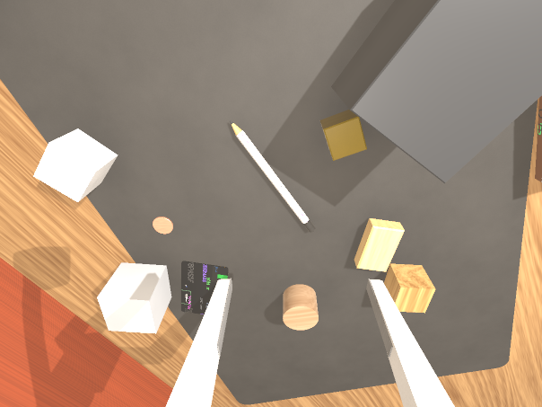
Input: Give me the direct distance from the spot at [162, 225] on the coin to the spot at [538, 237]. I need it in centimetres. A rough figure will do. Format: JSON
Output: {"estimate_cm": 40}
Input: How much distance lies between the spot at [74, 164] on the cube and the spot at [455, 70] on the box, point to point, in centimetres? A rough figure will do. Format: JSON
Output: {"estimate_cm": 27}
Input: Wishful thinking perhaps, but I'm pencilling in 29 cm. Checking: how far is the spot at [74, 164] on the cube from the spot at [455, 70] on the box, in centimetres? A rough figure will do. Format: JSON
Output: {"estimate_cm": 27}
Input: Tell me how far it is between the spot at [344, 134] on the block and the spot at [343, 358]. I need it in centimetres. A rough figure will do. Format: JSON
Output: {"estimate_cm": 34}
